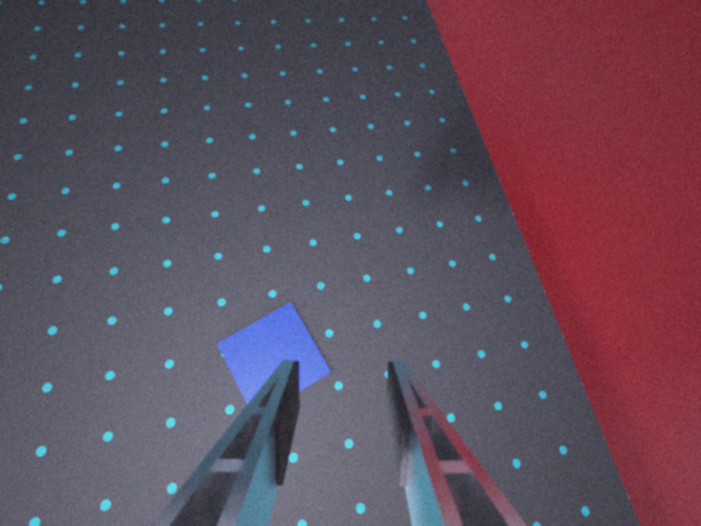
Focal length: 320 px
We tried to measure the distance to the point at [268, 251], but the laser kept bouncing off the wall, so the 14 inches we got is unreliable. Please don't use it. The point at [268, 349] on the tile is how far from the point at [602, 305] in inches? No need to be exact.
around 47 inches
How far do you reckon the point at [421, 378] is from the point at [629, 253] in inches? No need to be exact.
around 49 inches
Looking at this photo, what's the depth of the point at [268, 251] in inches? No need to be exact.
around 15 inches
